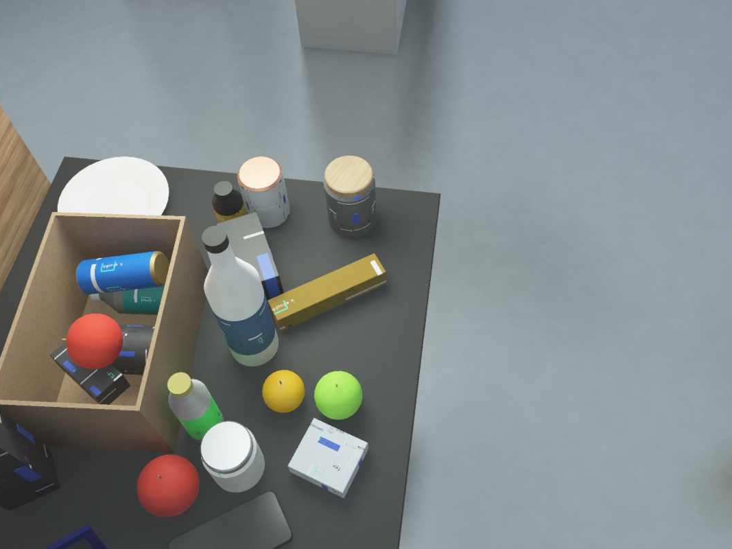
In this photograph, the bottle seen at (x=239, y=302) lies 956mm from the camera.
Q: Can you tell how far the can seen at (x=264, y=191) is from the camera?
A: About 1162mm.
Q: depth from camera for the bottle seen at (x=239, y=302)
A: 956mm.
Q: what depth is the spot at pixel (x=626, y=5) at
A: About 2557mm.
